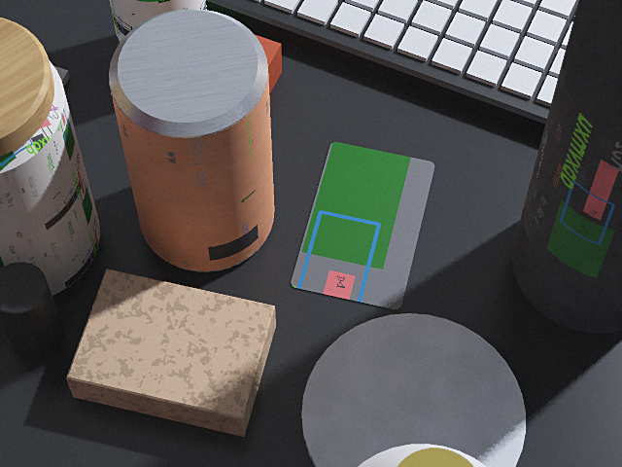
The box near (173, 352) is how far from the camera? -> about 59.3 centimeters
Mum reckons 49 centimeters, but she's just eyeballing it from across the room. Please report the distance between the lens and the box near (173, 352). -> about 59.3 centimeters
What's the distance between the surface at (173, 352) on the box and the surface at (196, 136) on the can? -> about 10.9 centimeters
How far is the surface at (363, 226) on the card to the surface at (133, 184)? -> about 11.9 centimeters
